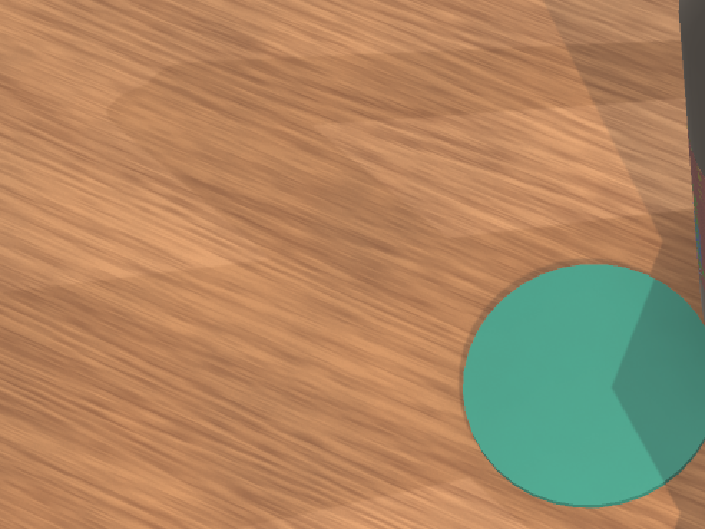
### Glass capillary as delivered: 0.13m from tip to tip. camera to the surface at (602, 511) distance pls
0.899m

